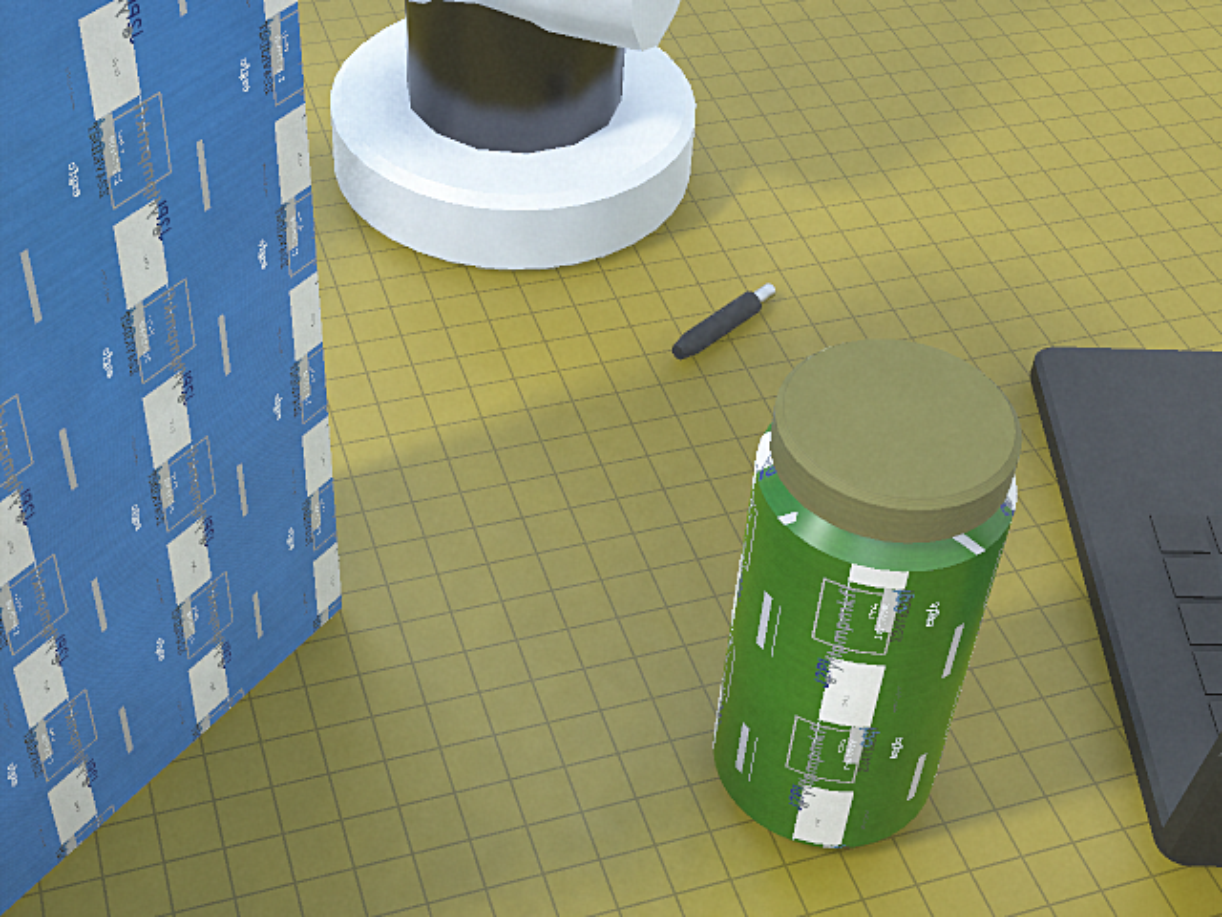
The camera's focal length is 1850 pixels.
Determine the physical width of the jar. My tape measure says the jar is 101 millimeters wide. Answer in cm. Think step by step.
Real size ≈ 10.1 cm, as given
No estimate is needed, so the answer is 10.1 cm.
